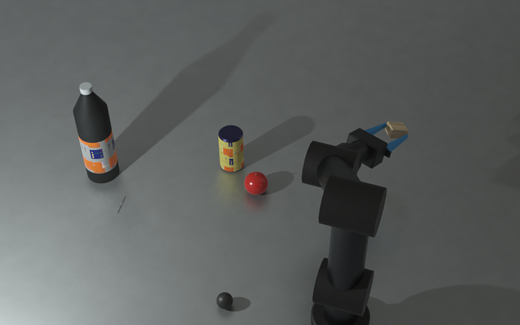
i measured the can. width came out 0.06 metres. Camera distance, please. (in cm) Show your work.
Actual span = 6.0 cm (your figure)
Opposite edges: (219, 148), (243, 148)
Apparent span = 243 - 219 = 24 px
Focal length: about 850 px
Distance = focal length * actual span / apparent span = 850 * 6.0 / 24 = 212.5 cm
